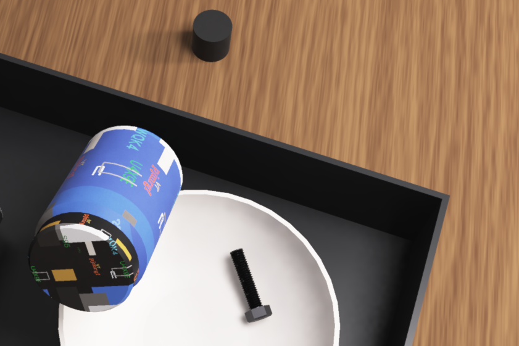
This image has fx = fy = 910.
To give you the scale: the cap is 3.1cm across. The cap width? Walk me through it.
Physical span = 3.1 cm (from the question)
There's nothing to calculate: the width is 3.1 cm.
